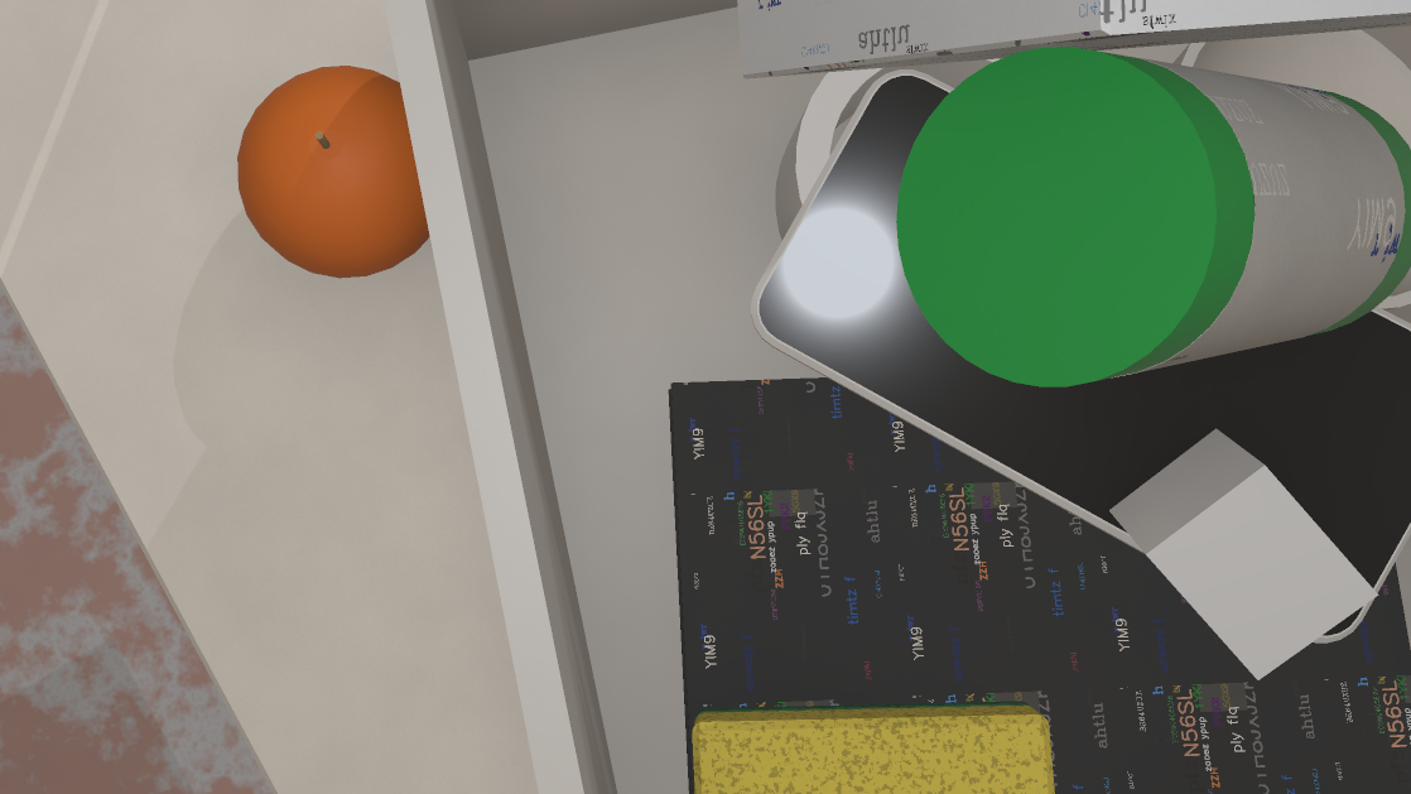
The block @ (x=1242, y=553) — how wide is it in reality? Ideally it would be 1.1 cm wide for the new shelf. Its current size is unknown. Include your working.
Distance ≈ 27.1 cm
Edges: (1188, 601), (1298, 504)
Span in pixels = sqrt((1298 - 1188)^2 + (601 - 504)^2) = 147 px
Focal length ≈ 1300 px
True span = distance * span in pixels / focal length = 27.1 * 147 / 1300 = 3.1 cm
